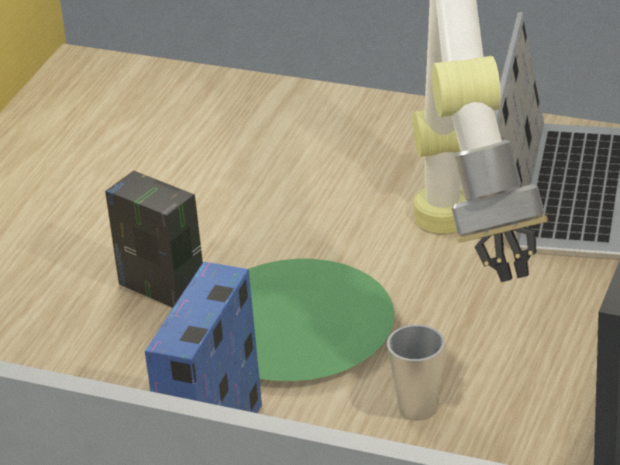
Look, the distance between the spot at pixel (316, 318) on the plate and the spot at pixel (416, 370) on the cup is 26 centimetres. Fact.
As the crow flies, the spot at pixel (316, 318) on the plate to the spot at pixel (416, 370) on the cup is 26 centimetres.
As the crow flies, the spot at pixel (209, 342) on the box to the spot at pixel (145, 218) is 36 centimetres.
